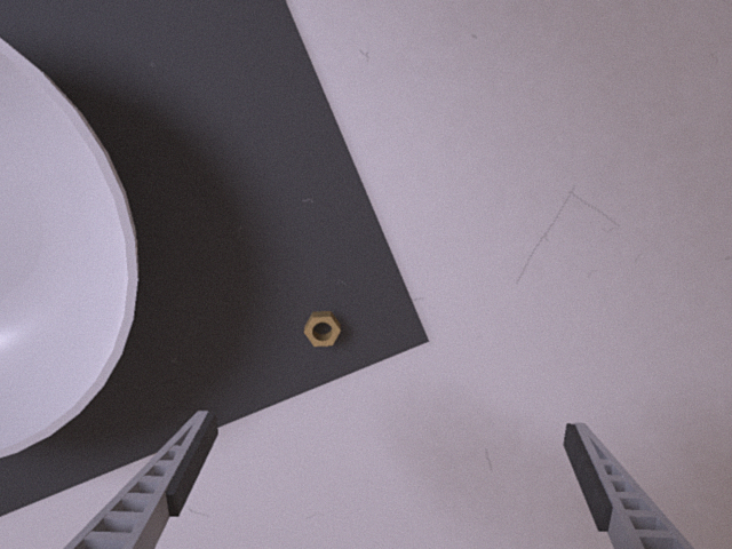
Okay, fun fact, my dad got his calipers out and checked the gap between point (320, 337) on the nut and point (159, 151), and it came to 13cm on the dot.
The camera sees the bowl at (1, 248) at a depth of 30cm.
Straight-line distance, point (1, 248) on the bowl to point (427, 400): 25cm.
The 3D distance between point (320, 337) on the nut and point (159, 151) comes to 13cm.
